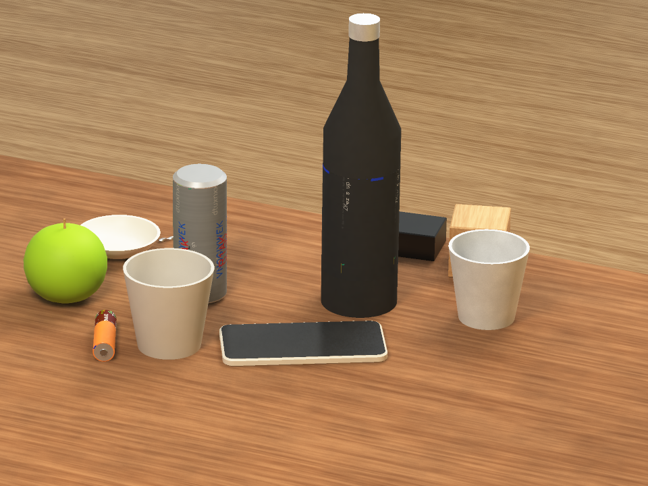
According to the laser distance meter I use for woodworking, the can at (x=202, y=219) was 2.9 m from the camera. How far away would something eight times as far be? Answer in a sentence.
Going by the figure you gave, it's 23.2 m.

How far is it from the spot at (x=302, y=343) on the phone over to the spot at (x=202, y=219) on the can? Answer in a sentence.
It comes to 0.14 m.

